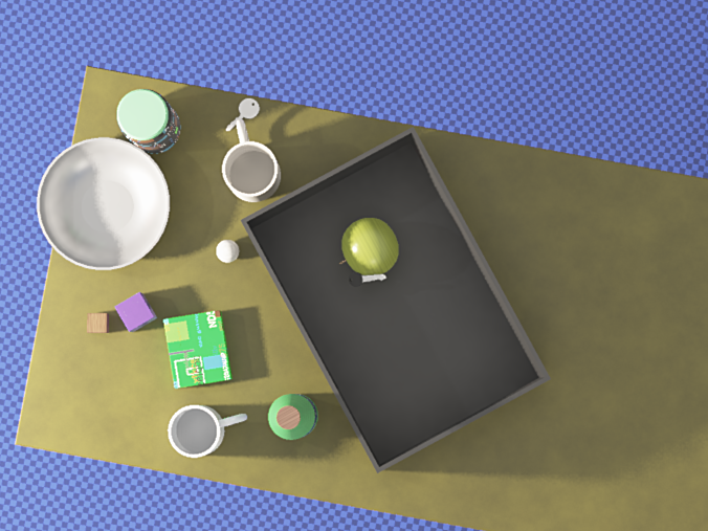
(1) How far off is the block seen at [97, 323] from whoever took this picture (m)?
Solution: roughly 3.02 m
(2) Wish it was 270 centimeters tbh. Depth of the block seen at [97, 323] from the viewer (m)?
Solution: roughly 3.02 m
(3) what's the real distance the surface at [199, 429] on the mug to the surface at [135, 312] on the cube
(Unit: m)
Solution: roughly 0.18 m
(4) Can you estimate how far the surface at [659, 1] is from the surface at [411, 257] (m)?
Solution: roughly 1.04 m
